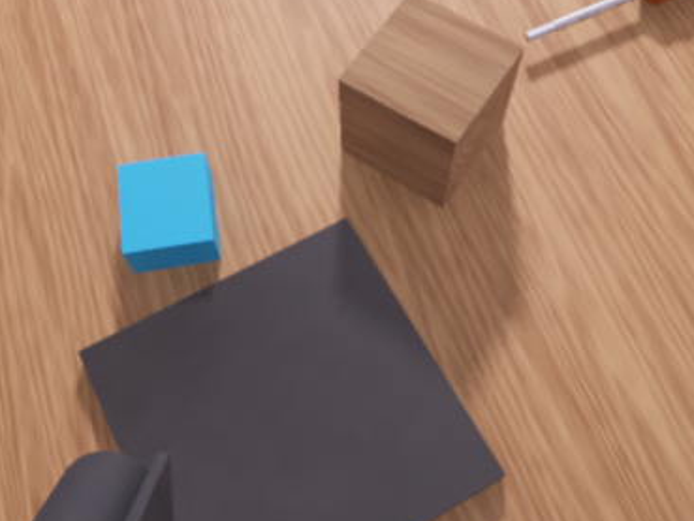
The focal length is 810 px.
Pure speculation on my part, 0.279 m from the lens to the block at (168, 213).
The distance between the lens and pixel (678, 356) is 0.212 m.
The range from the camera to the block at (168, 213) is 0.216 m.
